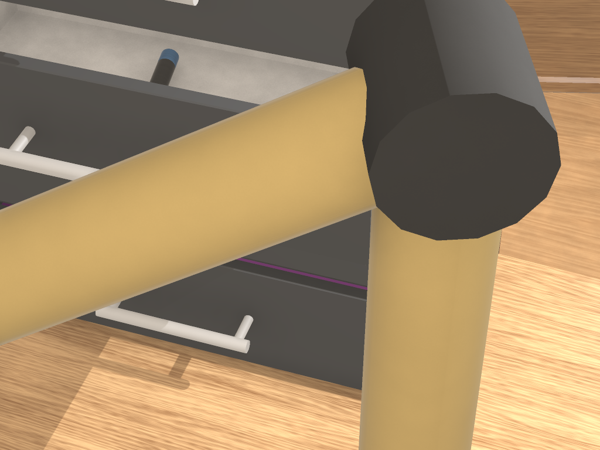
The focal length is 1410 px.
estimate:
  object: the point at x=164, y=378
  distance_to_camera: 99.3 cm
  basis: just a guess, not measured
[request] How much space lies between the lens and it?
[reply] Measured from the camera, the point at x=164, y=378 is 121 cm away.
